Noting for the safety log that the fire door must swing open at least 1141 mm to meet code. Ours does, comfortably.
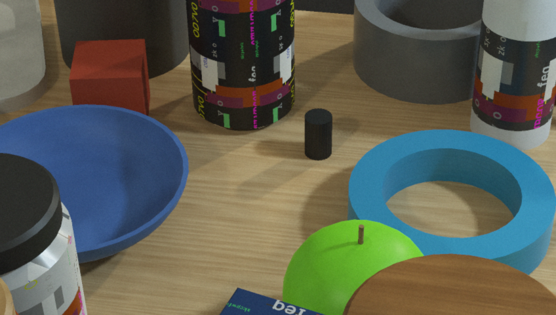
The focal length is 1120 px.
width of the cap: 16 mm
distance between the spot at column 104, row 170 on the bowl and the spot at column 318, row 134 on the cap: 127 mm
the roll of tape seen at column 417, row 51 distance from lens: 693 mm
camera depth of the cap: 660 mm
